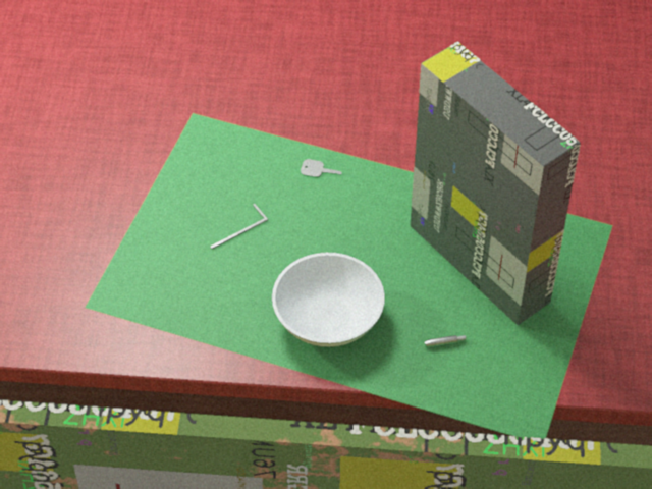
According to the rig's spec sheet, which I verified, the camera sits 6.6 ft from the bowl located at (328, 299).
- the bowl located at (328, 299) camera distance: 6.6 ft.
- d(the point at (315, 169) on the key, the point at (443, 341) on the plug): 1.1 ft.
